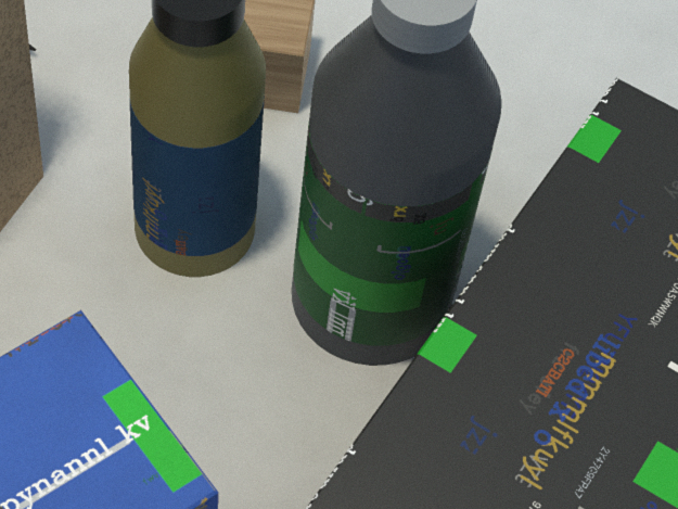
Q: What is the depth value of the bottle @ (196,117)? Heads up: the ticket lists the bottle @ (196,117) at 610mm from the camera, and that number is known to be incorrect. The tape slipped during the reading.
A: 584mm.
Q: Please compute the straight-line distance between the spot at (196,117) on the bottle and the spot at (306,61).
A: 134mm.
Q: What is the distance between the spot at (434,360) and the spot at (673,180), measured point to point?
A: 108mm.
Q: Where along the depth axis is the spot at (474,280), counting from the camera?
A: 574mm.
